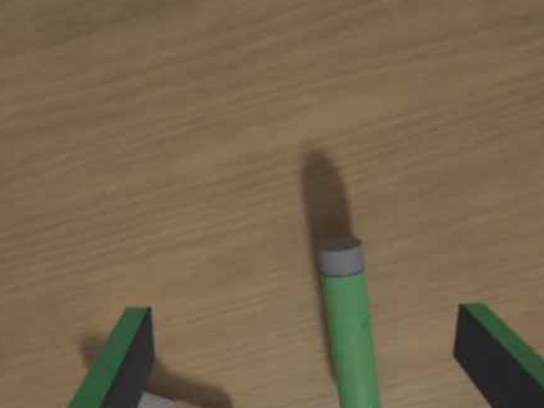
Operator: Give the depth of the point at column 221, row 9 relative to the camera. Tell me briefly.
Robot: About 17.1cm from the camera.
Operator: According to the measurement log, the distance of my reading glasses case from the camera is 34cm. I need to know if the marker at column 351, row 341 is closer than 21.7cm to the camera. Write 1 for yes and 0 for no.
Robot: 1
